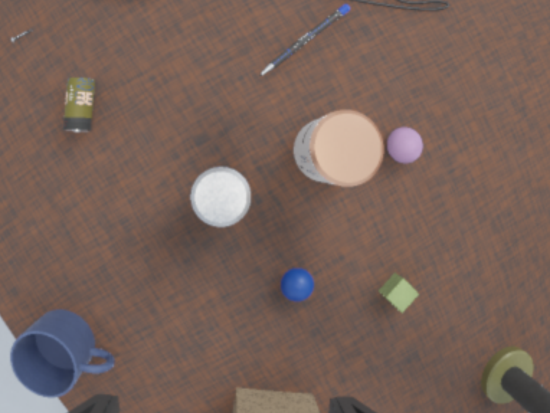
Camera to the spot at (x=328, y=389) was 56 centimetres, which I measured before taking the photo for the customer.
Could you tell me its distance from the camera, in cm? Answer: 56 cm.
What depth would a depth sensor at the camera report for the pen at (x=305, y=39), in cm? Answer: 50.3 cm.
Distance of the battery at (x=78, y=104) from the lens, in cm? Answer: 46 cm.
